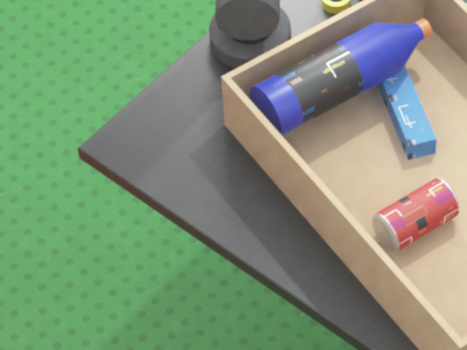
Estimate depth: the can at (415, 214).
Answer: ~2.85 m.
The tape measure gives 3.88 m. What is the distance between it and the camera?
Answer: 3.88 m.
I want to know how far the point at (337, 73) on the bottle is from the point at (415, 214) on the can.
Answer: ~0.35 m.
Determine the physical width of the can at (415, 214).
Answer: ~0.09 m.
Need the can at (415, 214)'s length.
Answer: ~0.18 m.
